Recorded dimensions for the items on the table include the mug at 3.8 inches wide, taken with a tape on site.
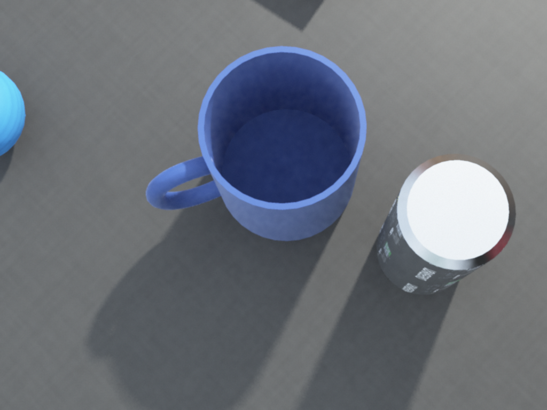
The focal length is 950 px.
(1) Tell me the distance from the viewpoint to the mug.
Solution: Approx. 26.5 inches
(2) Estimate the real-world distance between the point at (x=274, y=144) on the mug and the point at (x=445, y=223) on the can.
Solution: Approx. 7.9 inches
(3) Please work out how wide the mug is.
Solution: 3.8 inches
